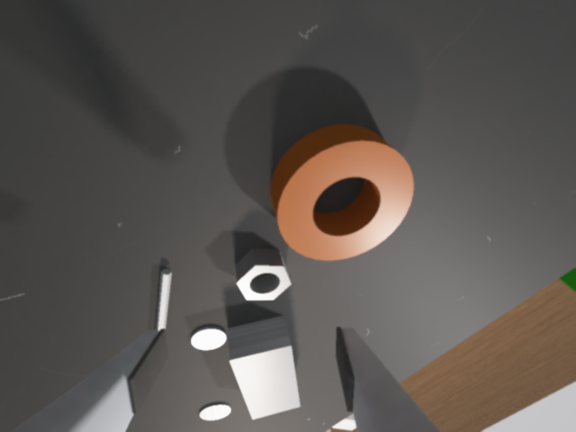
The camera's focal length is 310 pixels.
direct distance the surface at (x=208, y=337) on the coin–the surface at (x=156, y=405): 9.3 cm
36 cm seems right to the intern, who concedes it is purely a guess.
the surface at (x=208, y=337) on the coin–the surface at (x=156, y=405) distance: 9.3 cm
